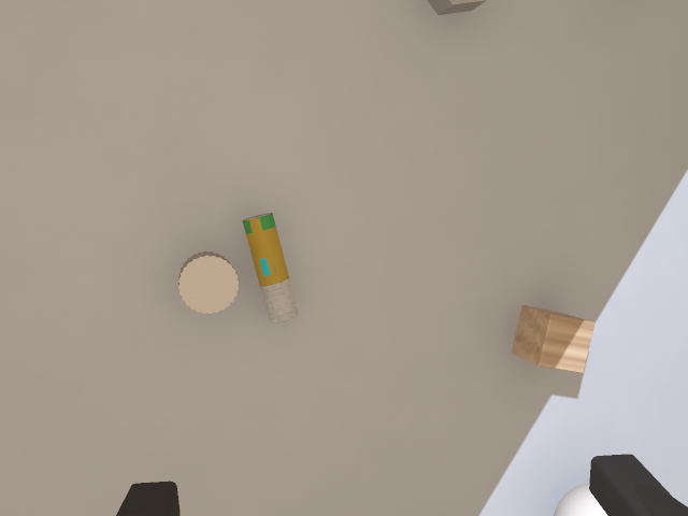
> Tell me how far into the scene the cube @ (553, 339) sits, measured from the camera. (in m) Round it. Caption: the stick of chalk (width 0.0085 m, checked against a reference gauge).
0.3 m
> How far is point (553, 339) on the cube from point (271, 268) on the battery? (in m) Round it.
0.15 m
